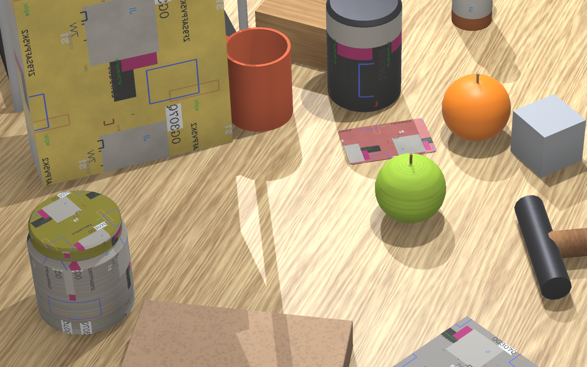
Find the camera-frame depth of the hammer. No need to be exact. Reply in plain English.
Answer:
148cm or so.
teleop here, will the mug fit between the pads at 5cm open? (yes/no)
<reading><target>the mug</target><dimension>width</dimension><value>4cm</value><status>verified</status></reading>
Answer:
Yes.
